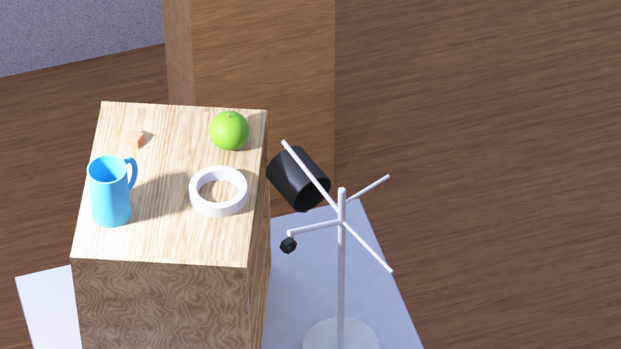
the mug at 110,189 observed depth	3.62 m
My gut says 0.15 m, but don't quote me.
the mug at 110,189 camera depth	3.62 m
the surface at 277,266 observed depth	4.2 m
